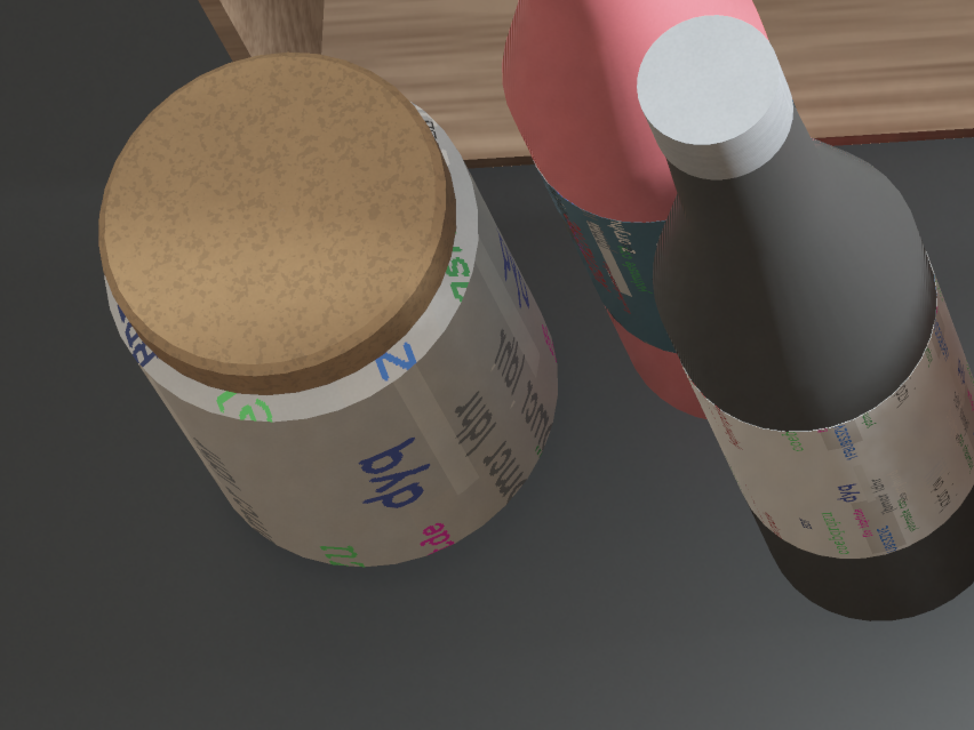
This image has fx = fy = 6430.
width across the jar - 0.09 m
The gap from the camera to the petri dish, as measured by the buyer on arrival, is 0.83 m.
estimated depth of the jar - 1.46 m
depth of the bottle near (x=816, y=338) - 1.39 m
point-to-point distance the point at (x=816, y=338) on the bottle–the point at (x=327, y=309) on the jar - 0.13 m
